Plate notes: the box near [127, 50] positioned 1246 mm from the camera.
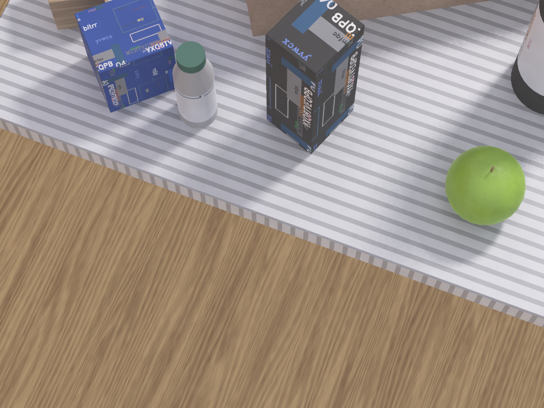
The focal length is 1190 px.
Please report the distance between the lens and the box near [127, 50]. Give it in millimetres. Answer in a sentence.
The camera is 1246 mm from the box near [127, 50].

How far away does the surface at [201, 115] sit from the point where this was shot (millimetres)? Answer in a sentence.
The camera is 1287 mm from the surface at [201, 115].

